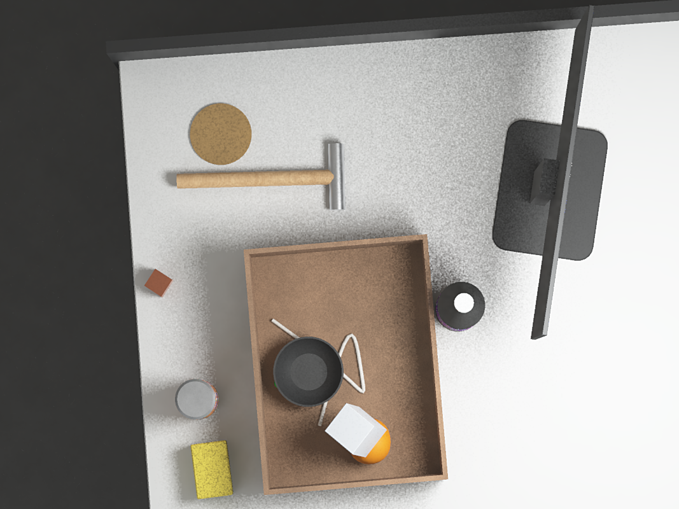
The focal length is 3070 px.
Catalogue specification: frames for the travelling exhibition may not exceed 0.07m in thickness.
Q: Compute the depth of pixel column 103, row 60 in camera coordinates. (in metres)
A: 5.83m
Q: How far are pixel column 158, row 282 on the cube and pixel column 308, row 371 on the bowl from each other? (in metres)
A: 0.29m
